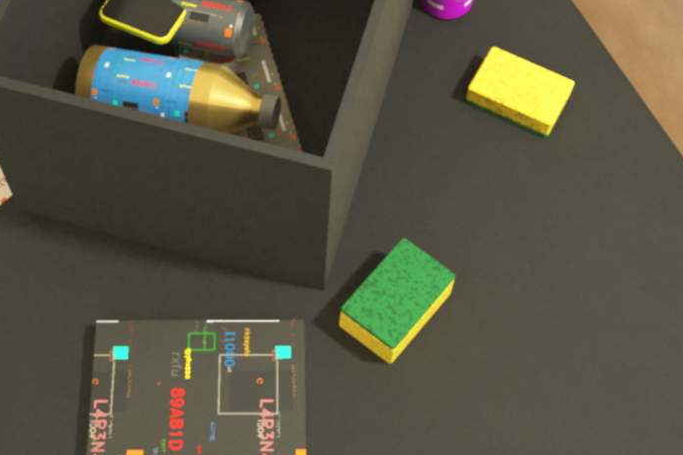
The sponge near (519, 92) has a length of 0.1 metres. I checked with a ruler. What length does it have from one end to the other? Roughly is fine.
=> 0.1 metres.
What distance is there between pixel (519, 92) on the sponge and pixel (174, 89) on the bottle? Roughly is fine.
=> 0.38 metres
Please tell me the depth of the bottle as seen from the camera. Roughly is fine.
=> The camera is 1.19 metres from the bottle.
